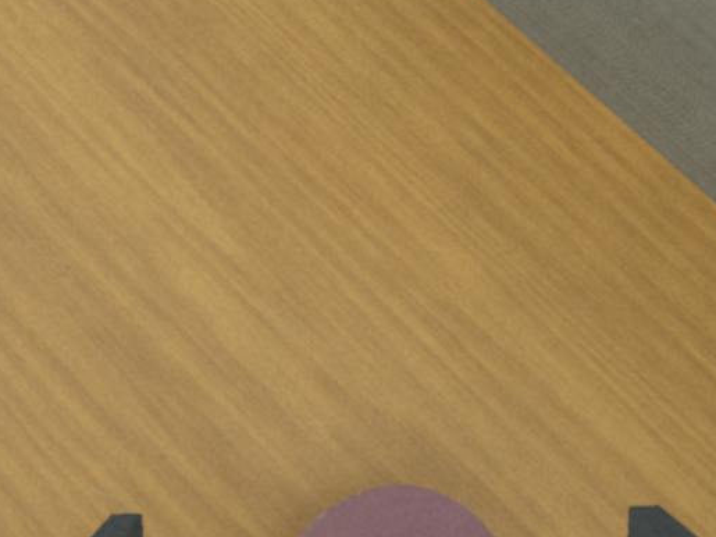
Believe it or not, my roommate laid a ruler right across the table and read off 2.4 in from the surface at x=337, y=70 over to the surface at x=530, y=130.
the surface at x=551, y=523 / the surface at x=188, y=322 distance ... 3.9 in
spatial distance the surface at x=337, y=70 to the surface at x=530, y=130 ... 2.4 in
